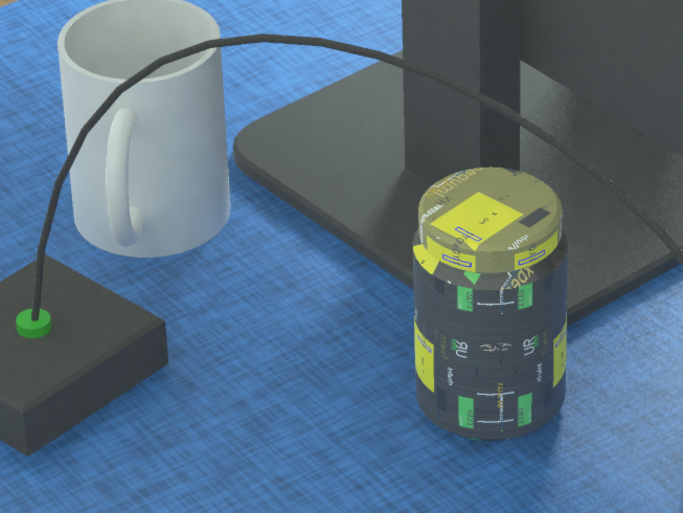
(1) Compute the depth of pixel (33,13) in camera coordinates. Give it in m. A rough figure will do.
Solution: Depth: 1.7 meters.
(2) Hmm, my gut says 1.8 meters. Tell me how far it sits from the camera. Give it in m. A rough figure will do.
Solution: Somewhere near 1.7 meters.
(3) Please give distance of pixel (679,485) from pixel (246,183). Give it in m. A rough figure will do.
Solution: Approximately 0.3 meters.
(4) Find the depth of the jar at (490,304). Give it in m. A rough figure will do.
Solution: Depth: 1.4 meters.
